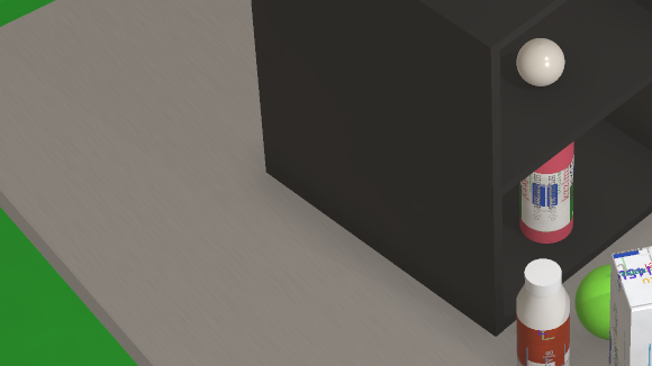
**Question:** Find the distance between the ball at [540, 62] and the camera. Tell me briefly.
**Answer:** Looks like 2.83 m.

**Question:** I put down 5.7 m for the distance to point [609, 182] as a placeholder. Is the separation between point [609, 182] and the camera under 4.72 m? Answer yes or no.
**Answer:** Yes

